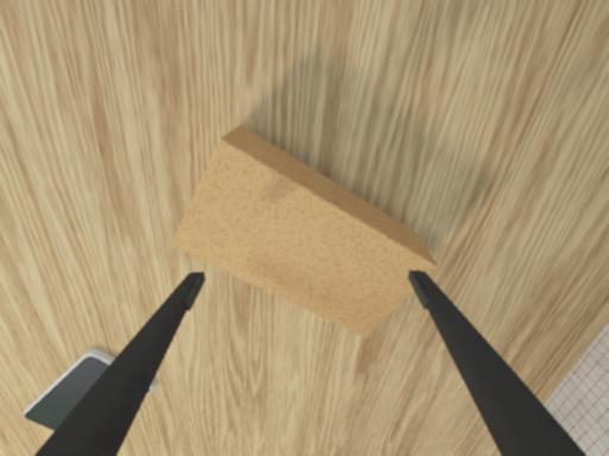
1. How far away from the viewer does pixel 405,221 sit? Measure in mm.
215 millimetres
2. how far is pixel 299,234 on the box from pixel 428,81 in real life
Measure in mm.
120 millimetres
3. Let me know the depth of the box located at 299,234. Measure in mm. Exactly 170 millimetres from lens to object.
170 millimetres
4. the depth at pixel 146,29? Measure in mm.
166 millimetres
